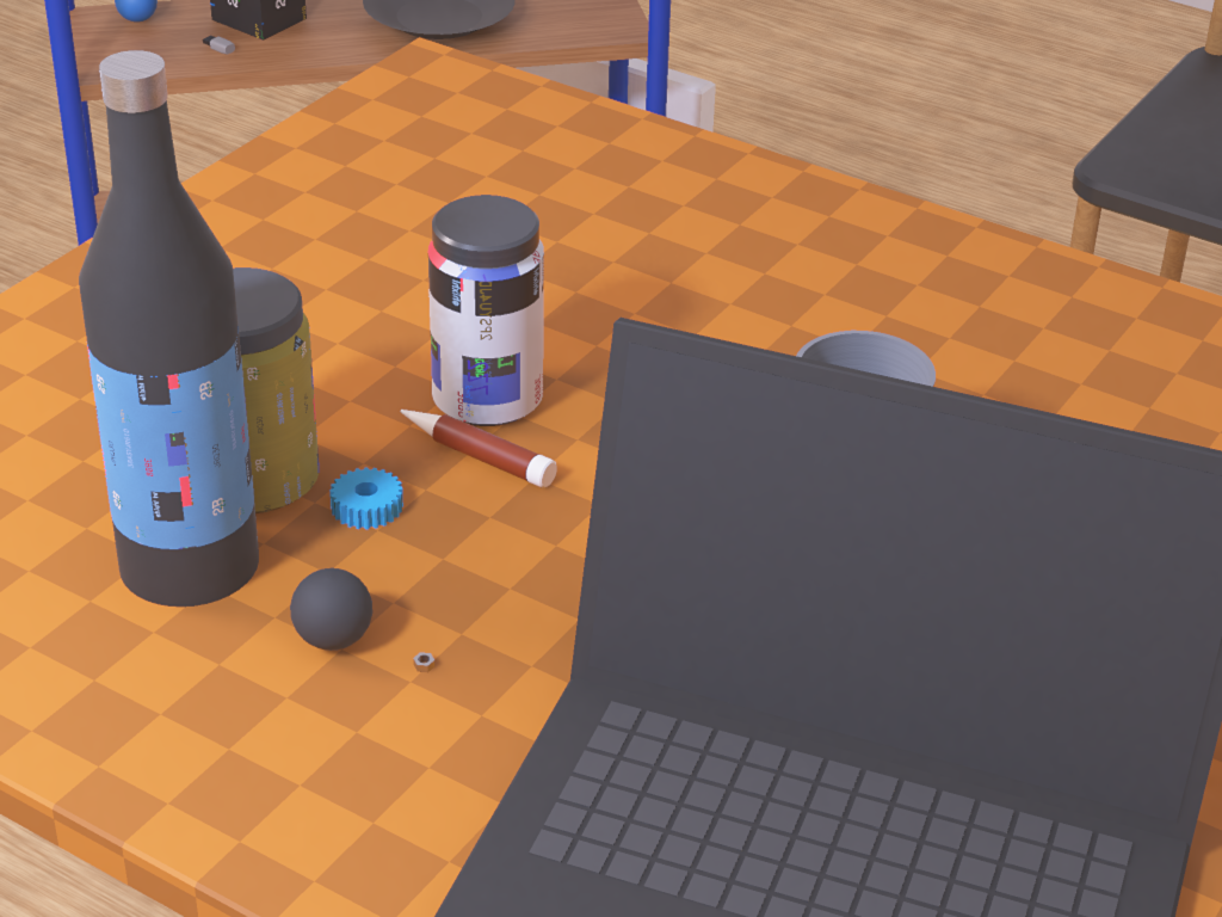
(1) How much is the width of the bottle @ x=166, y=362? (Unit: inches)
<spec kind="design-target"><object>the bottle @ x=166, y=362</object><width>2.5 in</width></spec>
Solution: Roughly 2.9 in.
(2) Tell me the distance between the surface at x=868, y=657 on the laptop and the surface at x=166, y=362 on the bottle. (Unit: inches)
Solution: Straight line: 14.7 in.
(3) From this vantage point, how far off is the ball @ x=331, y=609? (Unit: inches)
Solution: I'd estimate 45.2 in.
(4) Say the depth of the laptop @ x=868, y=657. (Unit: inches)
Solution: About 42.8 in.
